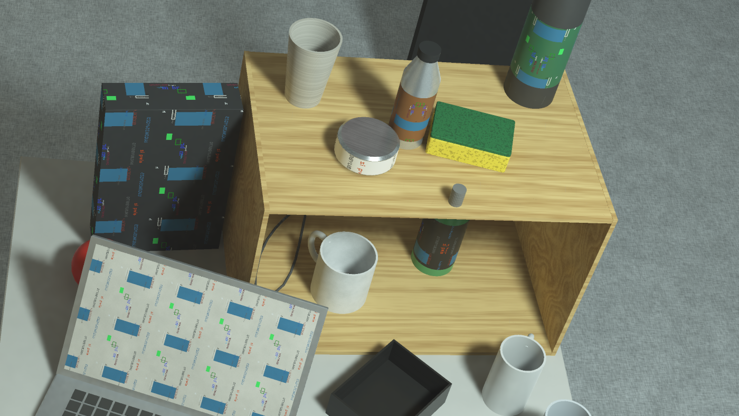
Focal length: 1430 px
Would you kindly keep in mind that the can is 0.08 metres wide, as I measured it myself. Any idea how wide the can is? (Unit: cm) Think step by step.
True size ≈ 8.0 cm (from the question)
No estimate is needed, so the answer is 8.0 cm.
